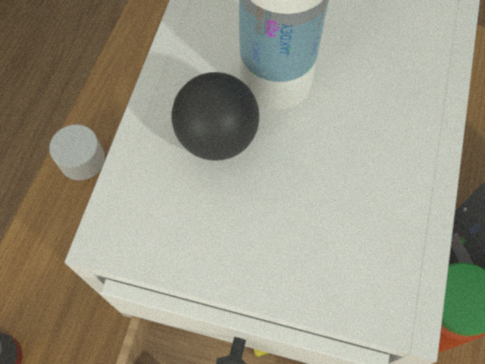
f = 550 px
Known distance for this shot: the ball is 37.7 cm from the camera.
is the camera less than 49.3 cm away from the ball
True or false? true
